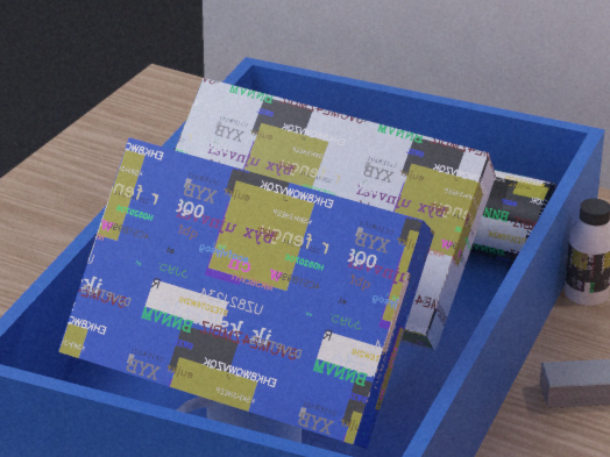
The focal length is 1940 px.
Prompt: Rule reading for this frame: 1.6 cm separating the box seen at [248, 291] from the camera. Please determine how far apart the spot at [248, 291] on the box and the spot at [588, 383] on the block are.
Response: Around 0.36 m.

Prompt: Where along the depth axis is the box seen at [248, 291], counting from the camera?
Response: Roughly 1.6 m. The 1.6 cm figure must have the wrong number or unit.

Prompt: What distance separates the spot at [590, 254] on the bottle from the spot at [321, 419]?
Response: Around 0.43 m.

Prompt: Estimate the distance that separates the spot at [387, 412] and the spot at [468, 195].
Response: Around 0.21 m.

